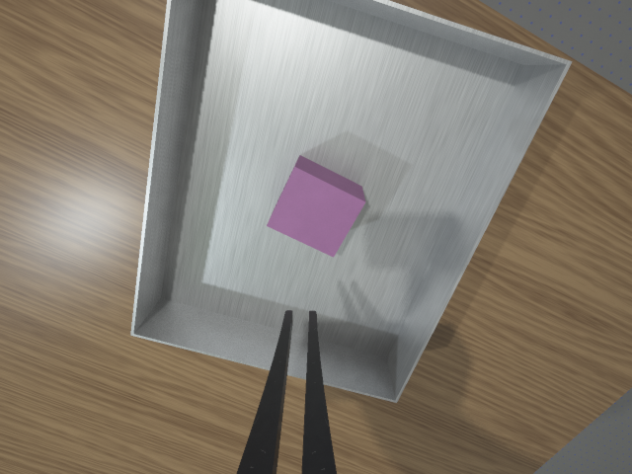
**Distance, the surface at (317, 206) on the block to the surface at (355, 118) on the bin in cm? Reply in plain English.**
They're about 7.5 cm apart.

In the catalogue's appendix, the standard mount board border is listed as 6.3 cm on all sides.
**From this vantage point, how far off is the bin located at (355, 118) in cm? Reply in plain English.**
It's 29.2 cm away.

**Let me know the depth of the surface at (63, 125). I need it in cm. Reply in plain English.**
Depth: 30.7 cm.

